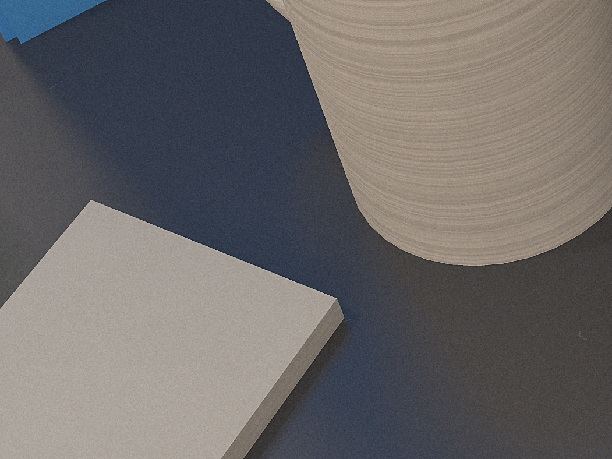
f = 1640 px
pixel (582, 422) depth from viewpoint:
333 millimetres
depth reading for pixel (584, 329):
347 millimetres
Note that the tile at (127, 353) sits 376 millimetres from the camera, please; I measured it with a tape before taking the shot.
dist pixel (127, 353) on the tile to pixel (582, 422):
105 millimetres
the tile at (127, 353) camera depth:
376 millimetres
